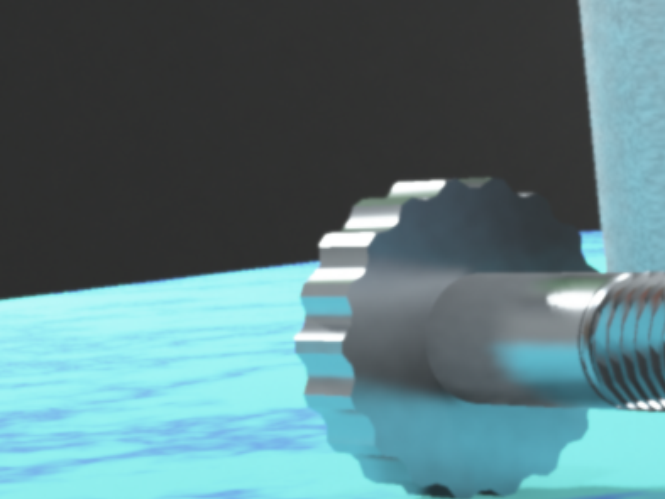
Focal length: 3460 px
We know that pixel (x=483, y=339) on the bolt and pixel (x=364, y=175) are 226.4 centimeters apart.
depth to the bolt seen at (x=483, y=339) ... 30.2 centimeters.
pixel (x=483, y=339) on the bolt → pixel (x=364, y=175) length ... 226.4 centimeters.
